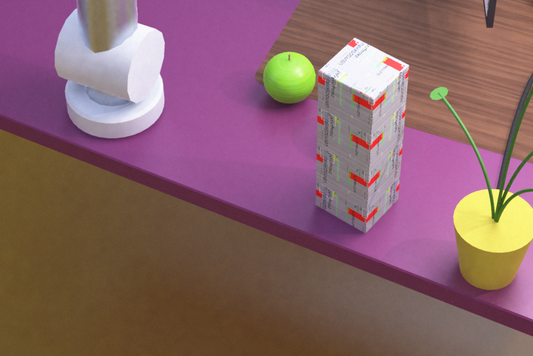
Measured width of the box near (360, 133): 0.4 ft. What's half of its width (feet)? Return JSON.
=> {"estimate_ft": 0.2}
